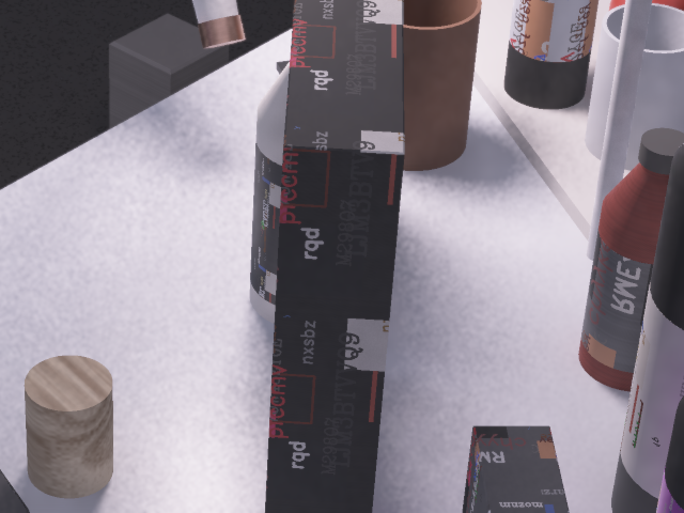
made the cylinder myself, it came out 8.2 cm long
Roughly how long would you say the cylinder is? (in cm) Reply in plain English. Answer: I'll go with the given 8.2 cm.
